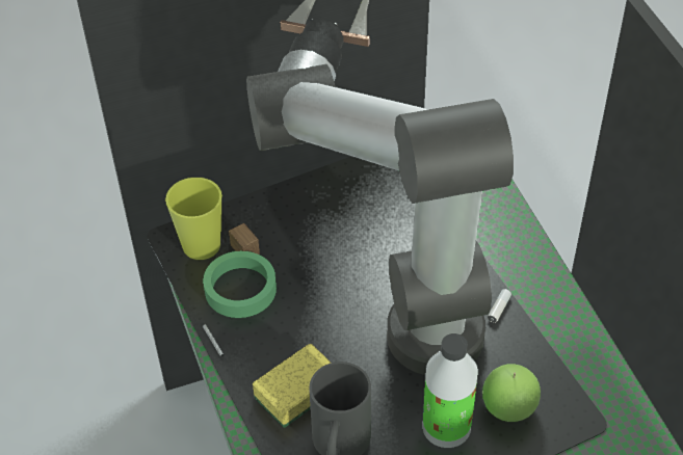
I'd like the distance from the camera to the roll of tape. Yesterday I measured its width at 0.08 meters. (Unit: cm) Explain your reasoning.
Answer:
Physical span ≈ 8.0 cm (given)
Opposite edges: (204, 284), (274, 284)
Span in pixels = 274 − 204 = 70 px
Focal length ≈ 1230 px
Distance from the camera = focal length × physical span / span in pixels = 1230 × 8.0 / 70 = 140.6 cm
